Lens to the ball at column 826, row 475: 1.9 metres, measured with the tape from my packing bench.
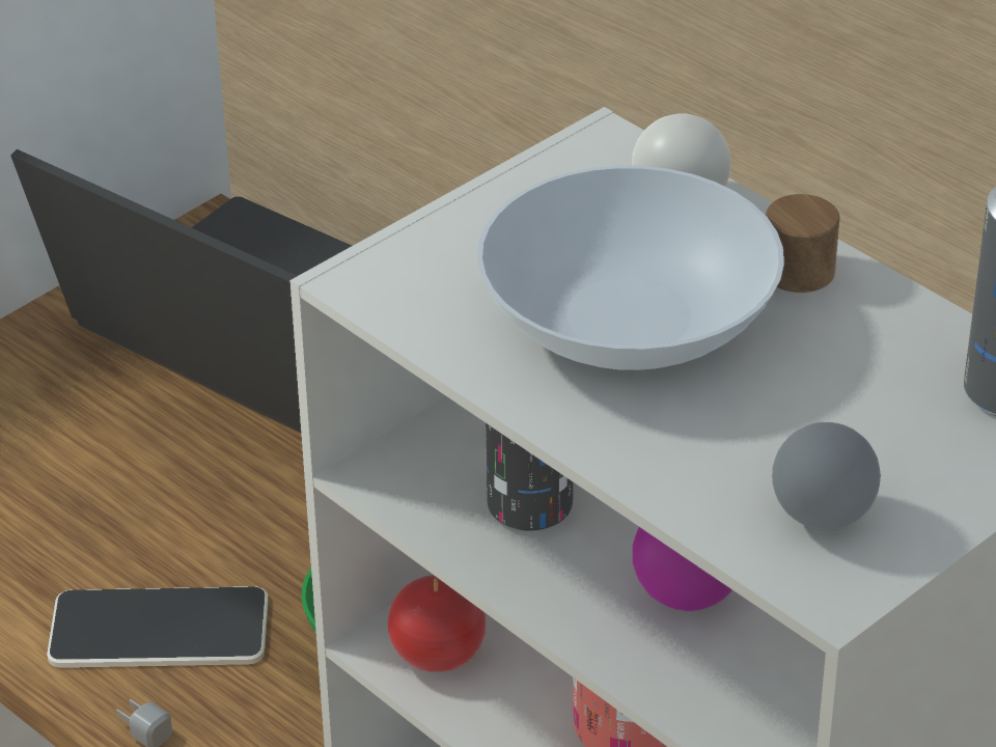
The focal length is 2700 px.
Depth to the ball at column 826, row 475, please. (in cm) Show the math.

Depth: about 190.0 cm, as given
Answer: 190.0 cm
